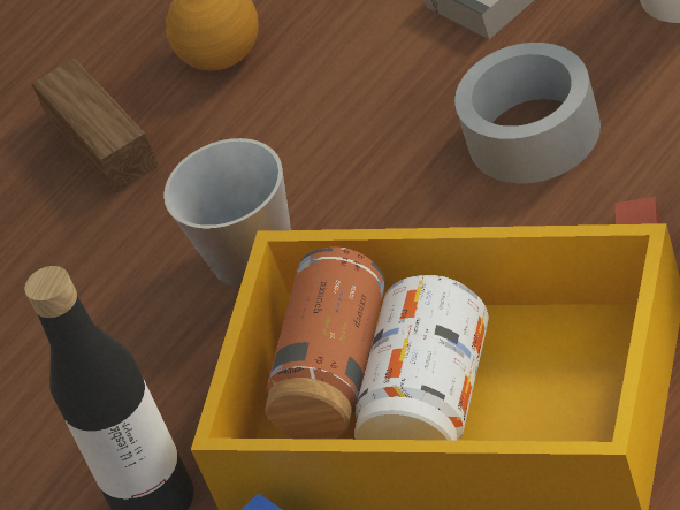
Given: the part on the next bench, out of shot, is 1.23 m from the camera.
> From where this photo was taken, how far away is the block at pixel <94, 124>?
Roughly 2.16 m
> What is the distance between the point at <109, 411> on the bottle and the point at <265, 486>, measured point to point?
Roughly 0.12 m
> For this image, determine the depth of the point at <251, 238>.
Roughly 2 m
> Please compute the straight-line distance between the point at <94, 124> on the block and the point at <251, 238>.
Roughly 0.22 m
